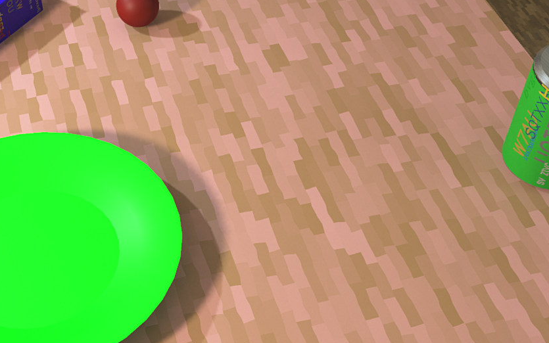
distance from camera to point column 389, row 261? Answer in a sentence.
The z-distance from the camera to point column 389, row 261 is 28 inches.

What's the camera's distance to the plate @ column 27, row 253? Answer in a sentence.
The range from the camera to the plate @ column 27, row 253 is 27.1 inches.

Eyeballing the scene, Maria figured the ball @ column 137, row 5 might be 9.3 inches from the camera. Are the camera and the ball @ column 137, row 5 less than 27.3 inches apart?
no

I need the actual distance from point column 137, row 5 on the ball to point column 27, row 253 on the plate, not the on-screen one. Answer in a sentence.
Measured in 3D, the distance from point column 137, row 5 on the ball to point column 27, row 253 on the plate is 11.3 inches.

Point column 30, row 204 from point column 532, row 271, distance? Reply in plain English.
Straight-line distance, point column 30, row 204 to point column 532, row 271: 16.1 inches.

